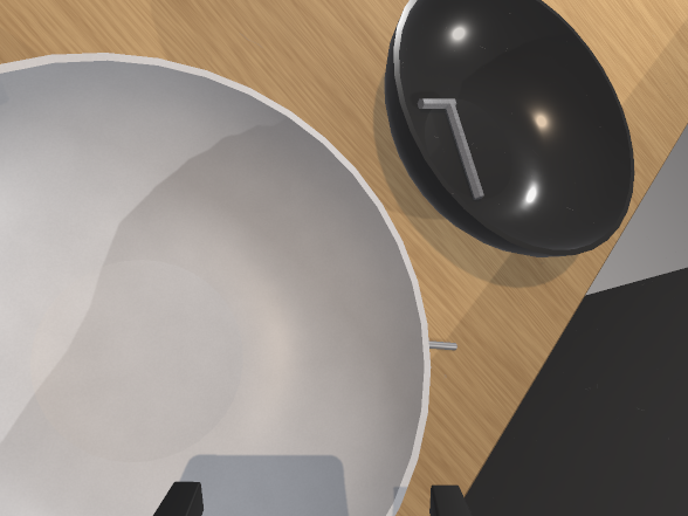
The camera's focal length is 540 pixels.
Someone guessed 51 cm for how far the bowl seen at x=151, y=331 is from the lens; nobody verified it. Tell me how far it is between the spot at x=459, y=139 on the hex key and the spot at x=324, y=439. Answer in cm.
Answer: Around 19 cm.
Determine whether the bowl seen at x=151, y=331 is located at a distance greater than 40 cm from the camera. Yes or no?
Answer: No.
